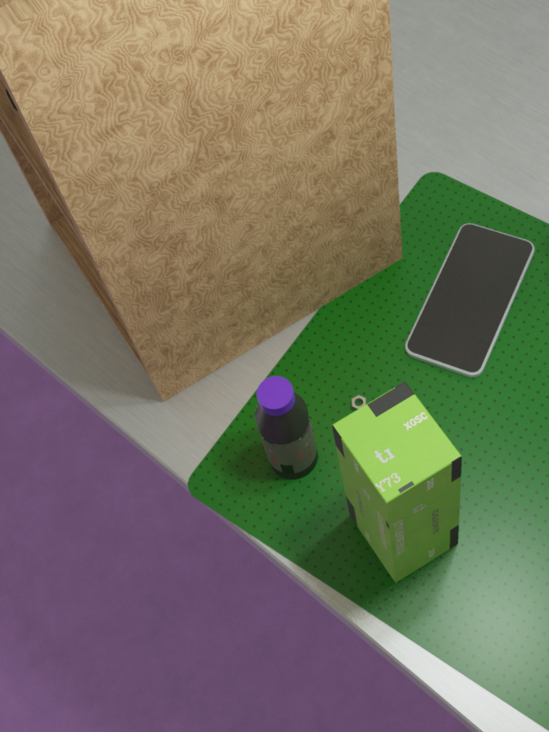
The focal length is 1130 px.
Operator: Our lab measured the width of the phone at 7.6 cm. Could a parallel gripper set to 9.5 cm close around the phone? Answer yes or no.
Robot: yes
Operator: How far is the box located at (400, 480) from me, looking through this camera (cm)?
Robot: The camera is 79.3 cm from the box located at (400, 480).
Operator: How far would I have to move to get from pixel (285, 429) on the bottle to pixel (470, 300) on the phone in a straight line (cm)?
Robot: It comes to 25 cm.
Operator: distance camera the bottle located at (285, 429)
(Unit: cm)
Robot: 92.2 cm from the camera.
